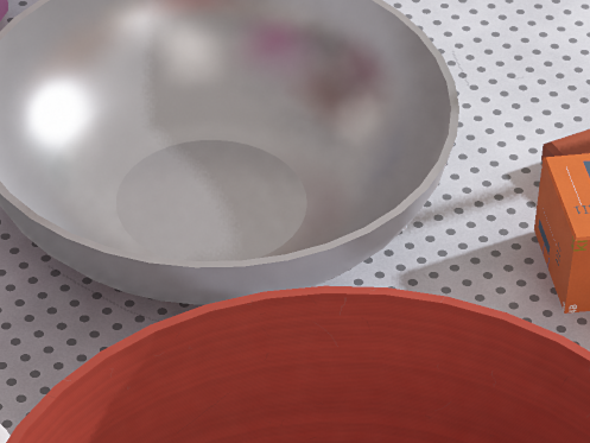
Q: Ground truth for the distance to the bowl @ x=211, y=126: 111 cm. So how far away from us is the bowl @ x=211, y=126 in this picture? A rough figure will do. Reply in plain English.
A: 111 cm.
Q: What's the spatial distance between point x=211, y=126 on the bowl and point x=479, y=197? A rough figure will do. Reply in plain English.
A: Straight line: 14 cm.
